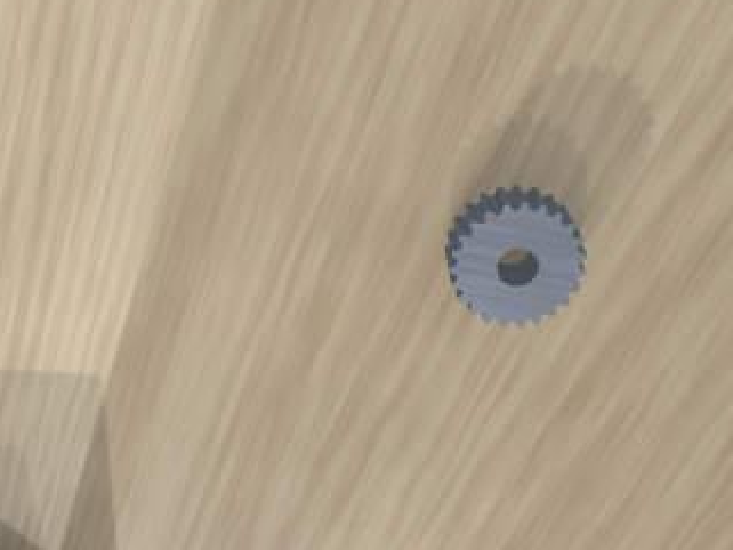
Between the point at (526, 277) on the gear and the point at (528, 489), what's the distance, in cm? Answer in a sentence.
The point at (526, 277) on the gear and the point at (528, 489) are 5.9 centimeters apart.

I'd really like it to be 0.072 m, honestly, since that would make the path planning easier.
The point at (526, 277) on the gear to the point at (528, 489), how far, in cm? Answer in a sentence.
The straight-line distance between the point at (526, 277) on the gear and the point at (528, 489) is 5.9 centimeters.

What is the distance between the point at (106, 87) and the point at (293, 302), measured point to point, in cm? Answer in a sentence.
A straight line from the point at (106, 87) to the point at (293, 302) would be 5.7 centimeters long.

